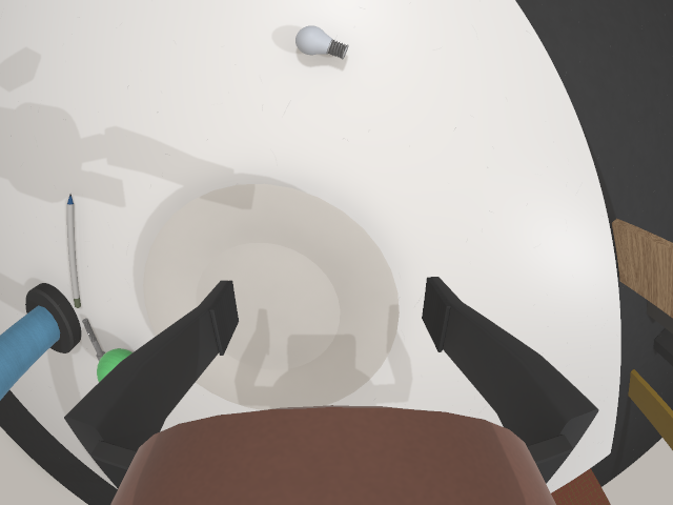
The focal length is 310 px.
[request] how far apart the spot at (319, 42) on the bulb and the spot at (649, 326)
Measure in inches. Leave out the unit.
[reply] 86.4
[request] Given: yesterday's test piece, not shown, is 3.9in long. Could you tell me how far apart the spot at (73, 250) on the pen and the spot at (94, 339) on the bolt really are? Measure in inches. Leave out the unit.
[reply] 4.2
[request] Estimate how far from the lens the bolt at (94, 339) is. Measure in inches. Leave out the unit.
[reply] 10.7
